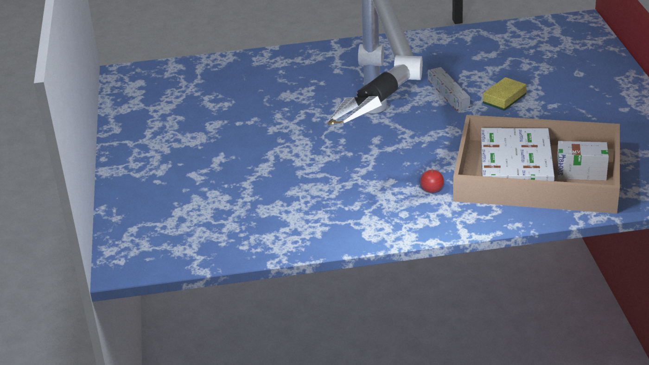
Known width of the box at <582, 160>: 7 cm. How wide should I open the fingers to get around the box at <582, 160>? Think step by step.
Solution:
Actual size ≈ 7.0 cm (from the question)
There's nothing to calculate: the width is 7.0 cm.
